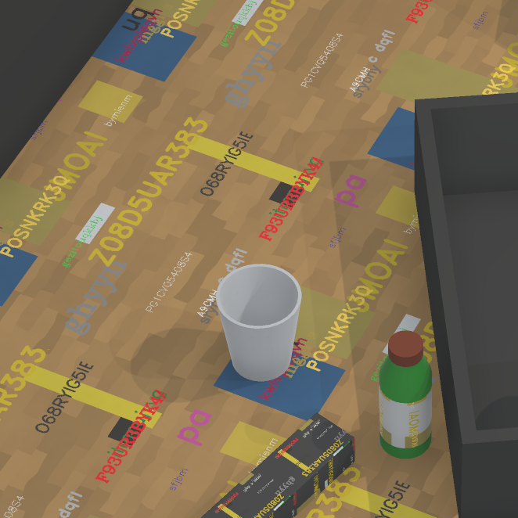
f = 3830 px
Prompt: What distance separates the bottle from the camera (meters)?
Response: Roughly 3.28m.

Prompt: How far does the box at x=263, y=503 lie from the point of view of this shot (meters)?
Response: It's about 3.27m away.

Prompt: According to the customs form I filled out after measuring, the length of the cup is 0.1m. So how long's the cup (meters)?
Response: That's given as 0.1m.

